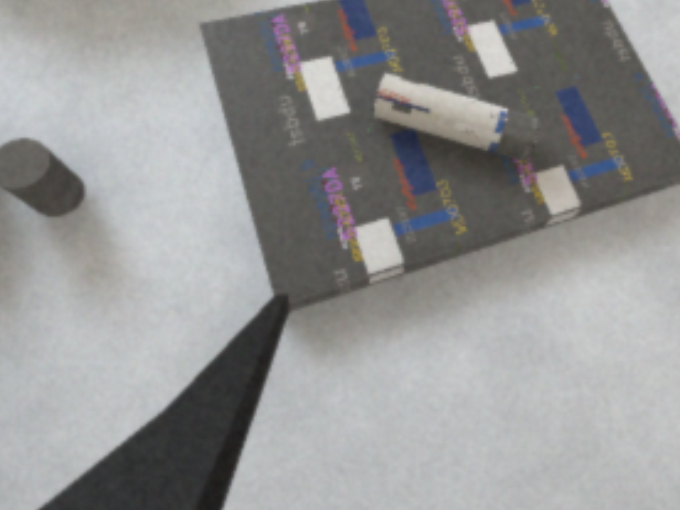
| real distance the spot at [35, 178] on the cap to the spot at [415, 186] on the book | 0.13 metres |
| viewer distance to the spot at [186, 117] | 0.25 metres |
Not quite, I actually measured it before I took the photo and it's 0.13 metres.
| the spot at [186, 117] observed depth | 0.13 metres |
